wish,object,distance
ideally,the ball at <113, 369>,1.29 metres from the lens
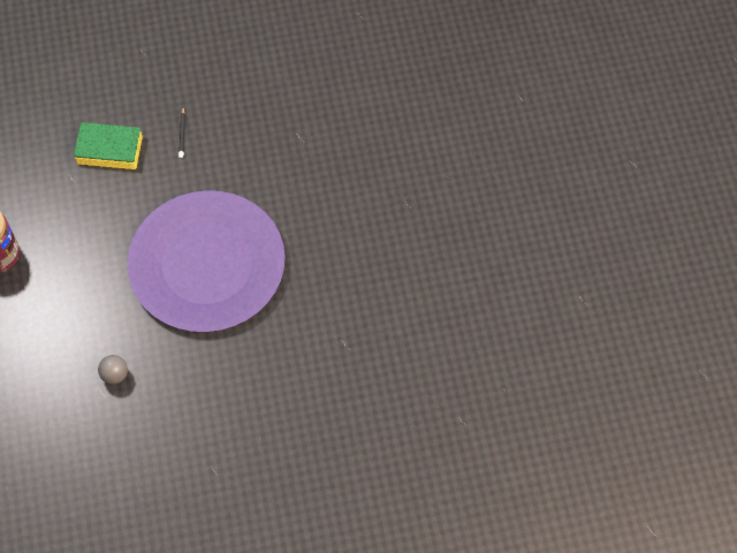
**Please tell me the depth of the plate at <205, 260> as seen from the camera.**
Approximately 2.18 metres

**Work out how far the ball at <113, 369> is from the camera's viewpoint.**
Approximately 2.06 metres

